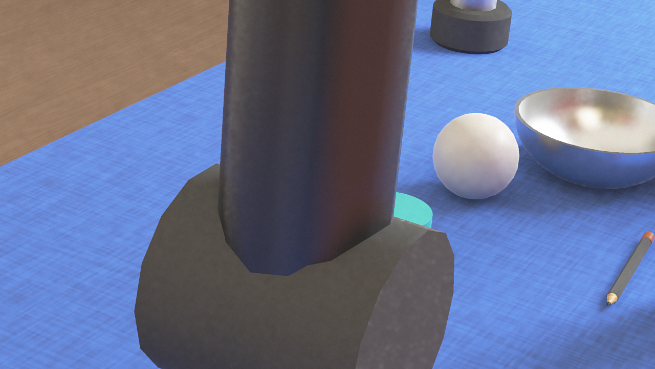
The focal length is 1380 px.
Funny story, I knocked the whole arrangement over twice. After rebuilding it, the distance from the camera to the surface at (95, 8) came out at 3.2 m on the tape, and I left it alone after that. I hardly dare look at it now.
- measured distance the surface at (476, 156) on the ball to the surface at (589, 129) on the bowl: 0.157 m
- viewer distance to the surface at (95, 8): 3.2 m
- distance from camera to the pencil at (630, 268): 0.821 m
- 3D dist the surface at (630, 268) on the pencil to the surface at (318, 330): 0.366 m
